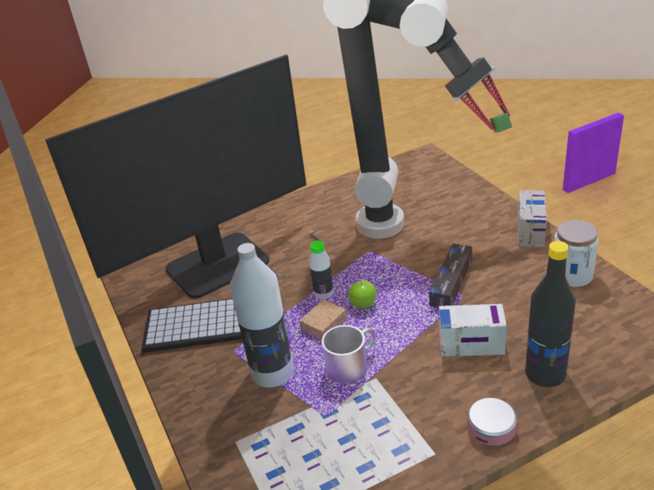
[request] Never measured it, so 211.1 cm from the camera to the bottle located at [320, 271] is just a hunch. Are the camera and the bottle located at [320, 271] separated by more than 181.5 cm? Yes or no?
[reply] No
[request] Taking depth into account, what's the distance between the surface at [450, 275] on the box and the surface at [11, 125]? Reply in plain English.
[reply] Somewhere around 92 cm.
